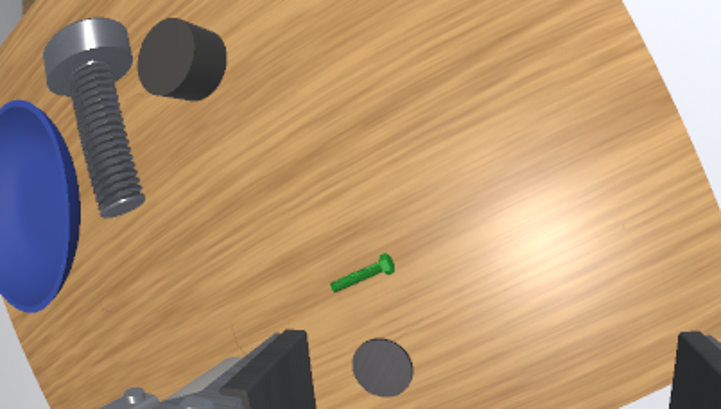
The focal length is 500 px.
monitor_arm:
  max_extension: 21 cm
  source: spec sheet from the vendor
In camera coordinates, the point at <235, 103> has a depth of 18.1 cm.
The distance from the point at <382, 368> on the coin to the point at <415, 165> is 7 cm.
